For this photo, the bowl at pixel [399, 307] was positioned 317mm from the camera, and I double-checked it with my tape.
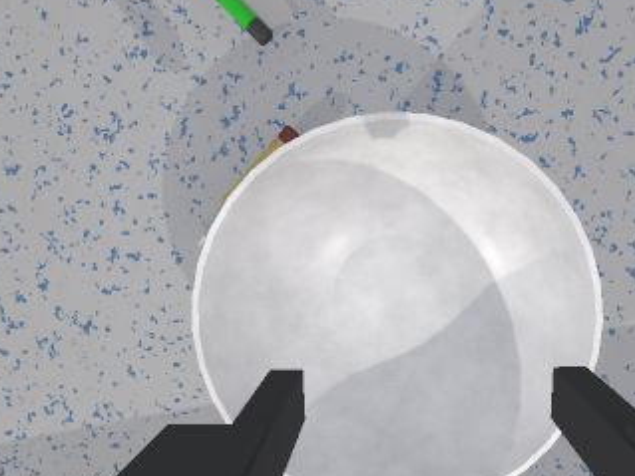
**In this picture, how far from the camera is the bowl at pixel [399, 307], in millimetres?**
317mm

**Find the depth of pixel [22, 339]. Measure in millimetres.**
approximately 365mm

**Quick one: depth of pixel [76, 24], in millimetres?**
approximately 344mm

